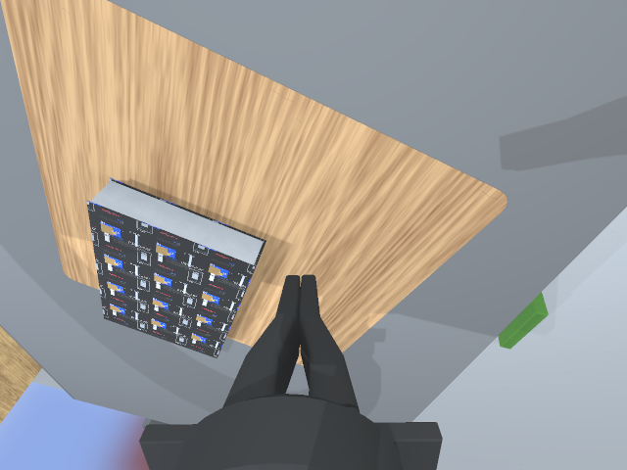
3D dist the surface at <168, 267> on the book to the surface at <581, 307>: 191.5 cm
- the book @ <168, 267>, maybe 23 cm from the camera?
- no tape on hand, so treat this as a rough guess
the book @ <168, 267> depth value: 34.8 cm
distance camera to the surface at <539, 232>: 27.6 cm
